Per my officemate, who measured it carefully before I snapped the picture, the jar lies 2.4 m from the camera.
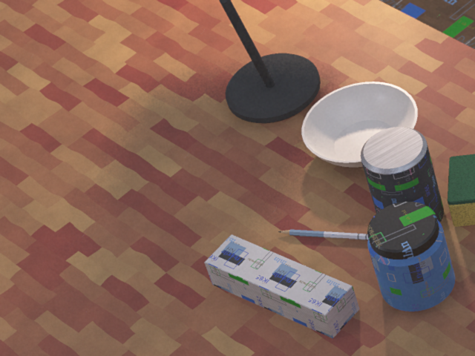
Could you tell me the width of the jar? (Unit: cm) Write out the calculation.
Depth ~ 240.0 cm (given)
Edge pixels: (373, 267), (446, 246)
Apparent size = sqrt((446 - 373)**2 + (267 - 246)**2) = 76 px
Focal length ~ 2250 px
Real size = depth * apparent size / focal length = 240.0 * 76 / 2250 = 8.1 cm
